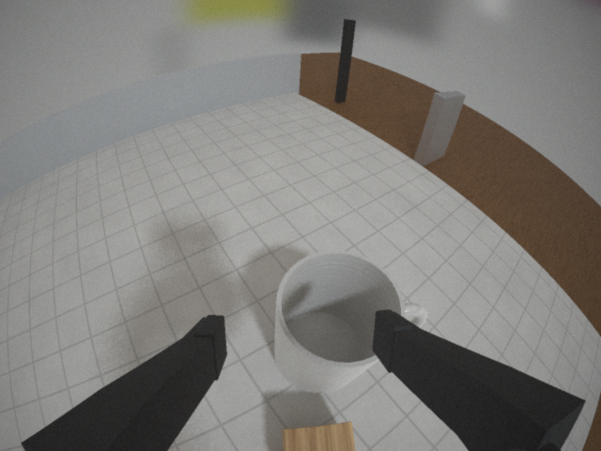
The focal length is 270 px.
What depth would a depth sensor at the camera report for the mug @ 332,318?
It's 9.9 inches away.

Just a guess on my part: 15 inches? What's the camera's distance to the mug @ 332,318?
Somewhere near 9.9 inches.

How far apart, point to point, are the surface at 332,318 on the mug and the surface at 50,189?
Around 20.7 inches.

